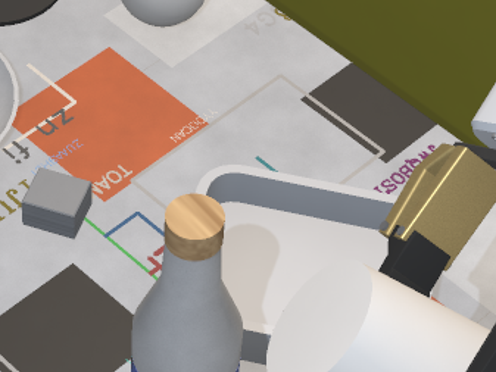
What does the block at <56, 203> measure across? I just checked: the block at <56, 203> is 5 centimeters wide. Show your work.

True size = 5.0 cm (as stated)
There's nothing to calculate: the width is 5.0 cm.
